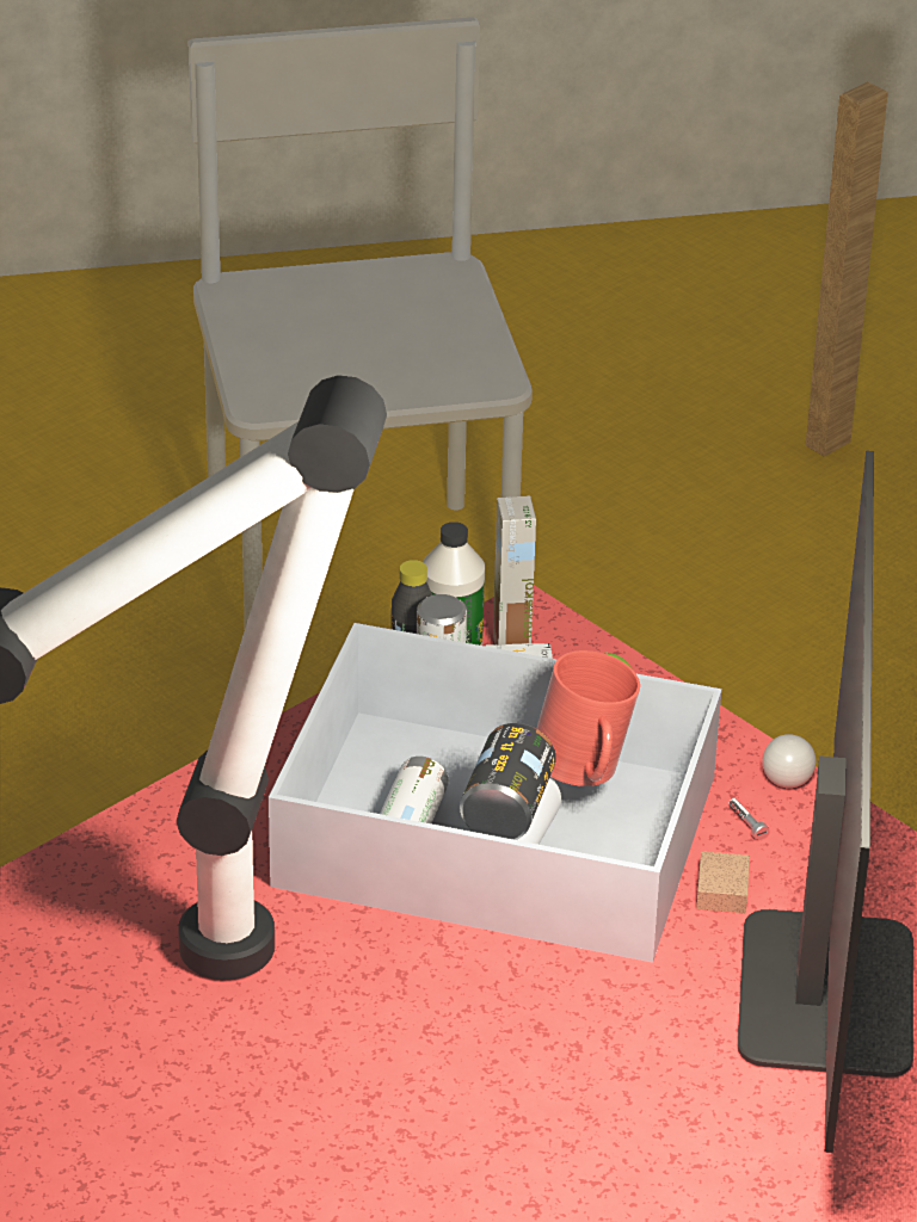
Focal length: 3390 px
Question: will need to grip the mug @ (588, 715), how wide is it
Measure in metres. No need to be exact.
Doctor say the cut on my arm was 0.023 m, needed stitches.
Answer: 0.1 m

